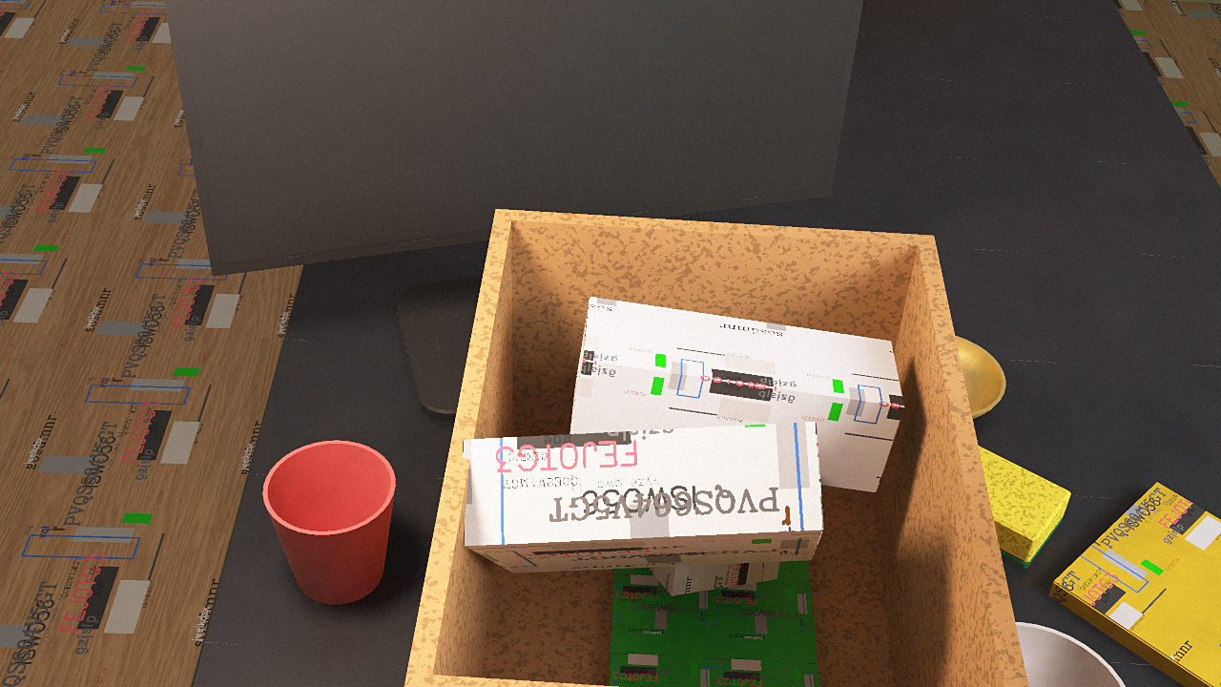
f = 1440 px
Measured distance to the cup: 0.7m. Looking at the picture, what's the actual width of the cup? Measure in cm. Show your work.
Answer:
Distance = 70.0 cm (given)
Edges: (282, 543), (393, 497)
Size in the image = sqrt((393 - 282)**2 + (543 - 497)**2) = 120 px
True size = distance * size in the image / focal length = 70.0 * 120 / 1440 = 5.8 cm
